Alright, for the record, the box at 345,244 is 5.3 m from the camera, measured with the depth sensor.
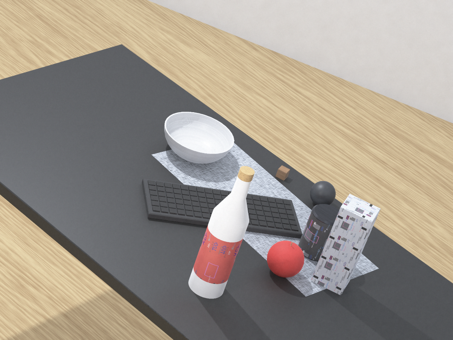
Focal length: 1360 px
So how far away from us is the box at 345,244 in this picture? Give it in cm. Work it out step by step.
Depth ≈ 530.0 cm (as stated)
No estimate is needed, so the answer is 530.0 cm.
